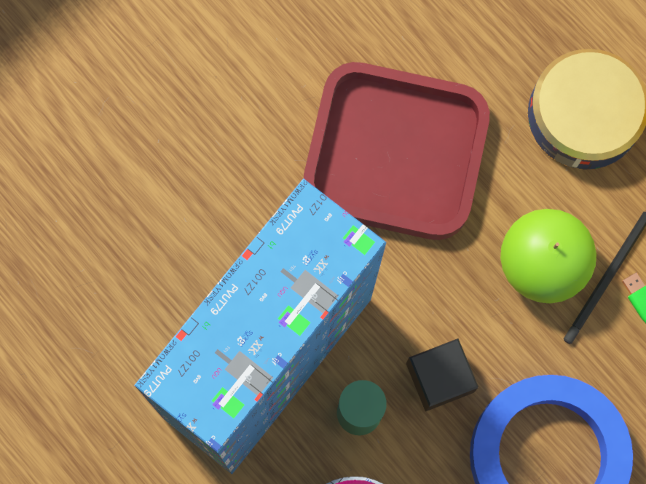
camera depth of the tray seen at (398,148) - 119.2 cm.
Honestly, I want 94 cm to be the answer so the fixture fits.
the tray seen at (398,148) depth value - 119.2 cm.
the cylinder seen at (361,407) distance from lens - 108.9 cm.
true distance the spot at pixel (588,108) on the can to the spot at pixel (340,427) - 29.3 cm.
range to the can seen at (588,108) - 116.7 cm.
